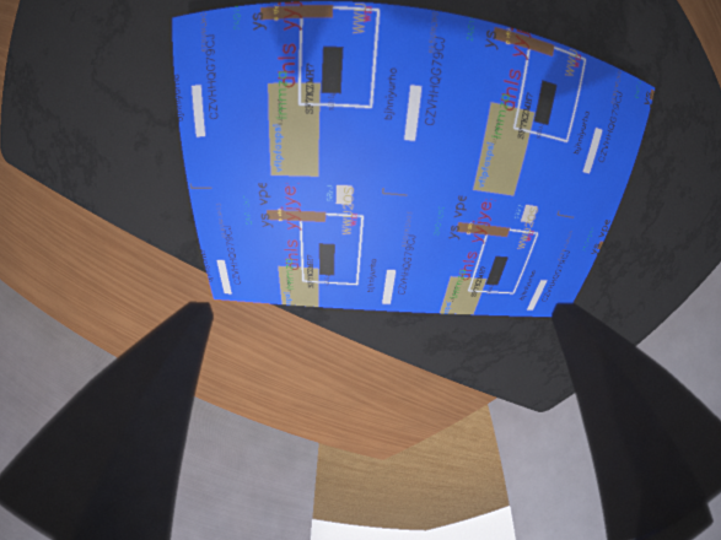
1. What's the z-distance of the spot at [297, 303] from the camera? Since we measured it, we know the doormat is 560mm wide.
about 197mm
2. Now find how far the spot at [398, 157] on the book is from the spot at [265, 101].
about 64mm
